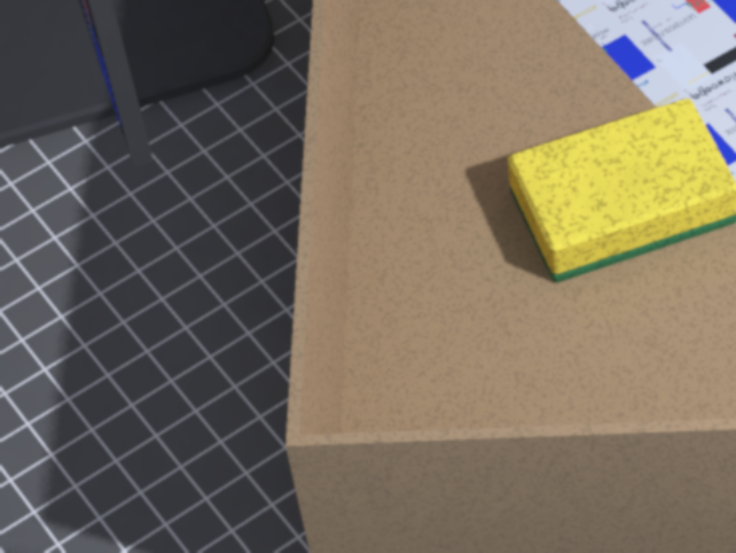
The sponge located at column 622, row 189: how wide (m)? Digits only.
0.062
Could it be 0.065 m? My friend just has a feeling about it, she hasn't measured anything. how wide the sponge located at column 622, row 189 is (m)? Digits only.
0.062
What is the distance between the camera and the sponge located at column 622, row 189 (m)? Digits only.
1.184
